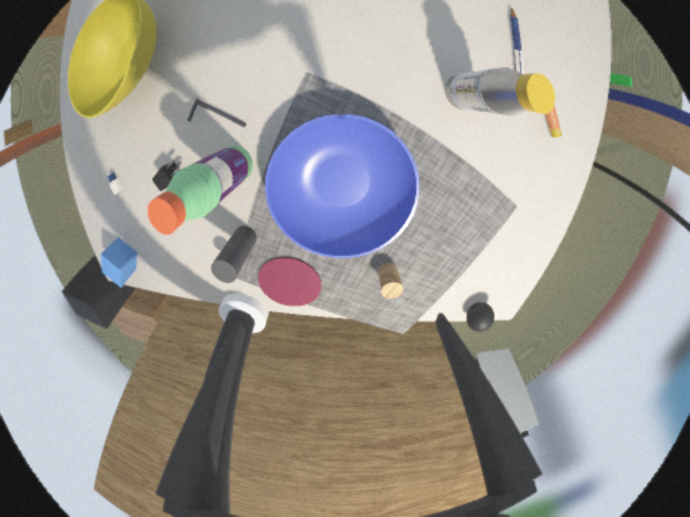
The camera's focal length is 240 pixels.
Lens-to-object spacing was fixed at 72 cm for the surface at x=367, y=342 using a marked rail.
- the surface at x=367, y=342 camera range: 72 cm
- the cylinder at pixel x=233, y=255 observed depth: 26 cm
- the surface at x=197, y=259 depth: 35 cm
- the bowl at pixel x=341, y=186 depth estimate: 28 cm
